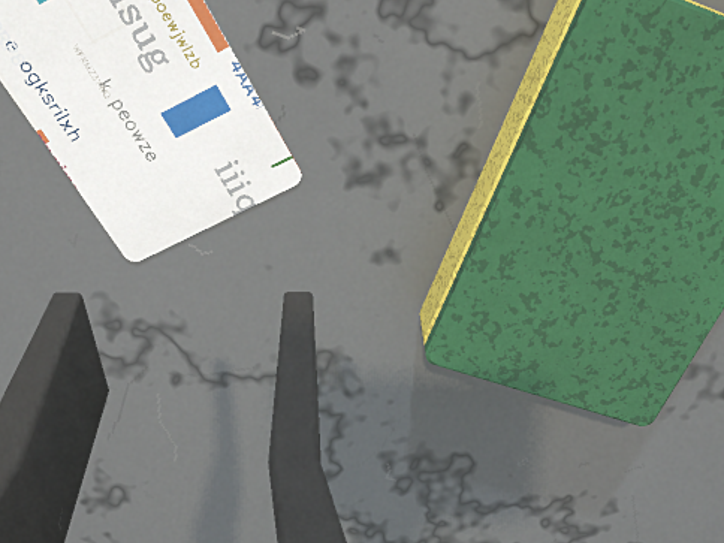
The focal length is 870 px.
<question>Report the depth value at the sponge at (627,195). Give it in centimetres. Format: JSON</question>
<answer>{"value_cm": 20}</answer>
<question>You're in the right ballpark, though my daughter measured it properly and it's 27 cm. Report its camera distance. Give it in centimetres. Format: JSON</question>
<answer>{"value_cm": 27}</answer>
